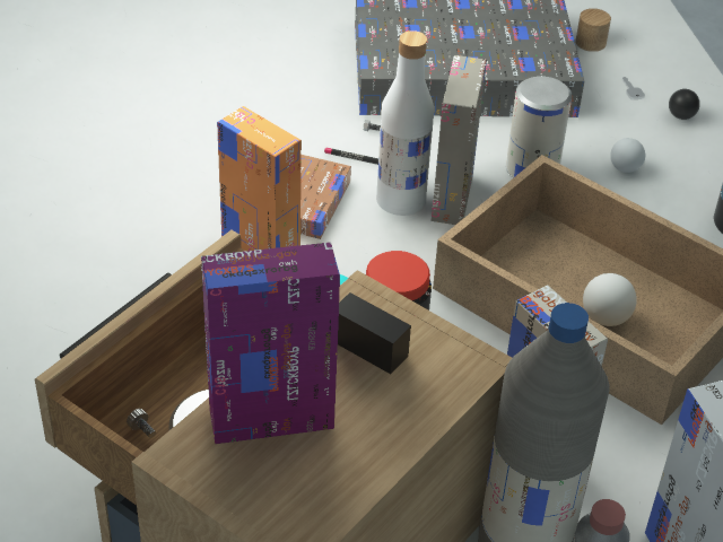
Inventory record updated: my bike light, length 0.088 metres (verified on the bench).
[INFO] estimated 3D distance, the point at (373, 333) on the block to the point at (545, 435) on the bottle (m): 0.165
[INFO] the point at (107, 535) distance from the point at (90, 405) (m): 0.126
